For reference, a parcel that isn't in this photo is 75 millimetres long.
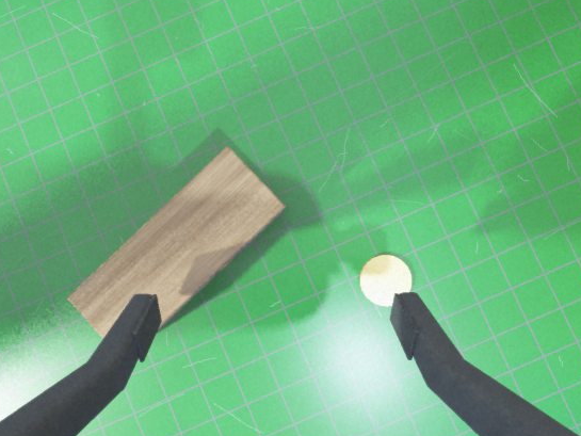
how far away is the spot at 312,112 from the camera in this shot 165 millimetres
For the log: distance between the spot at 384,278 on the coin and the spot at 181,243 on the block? 98 millimetres
